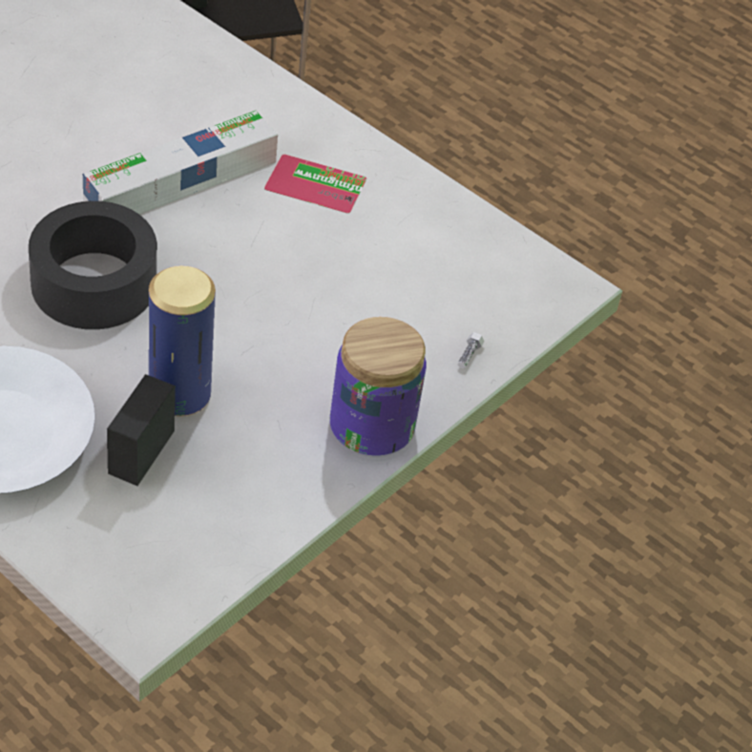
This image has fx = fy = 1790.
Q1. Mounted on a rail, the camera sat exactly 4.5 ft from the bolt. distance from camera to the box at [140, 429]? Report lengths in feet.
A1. 4.1 ft

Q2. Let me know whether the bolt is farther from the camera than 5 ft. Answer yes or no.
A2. No

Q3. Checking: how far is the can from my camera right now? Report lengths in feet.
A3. 4.1 ft

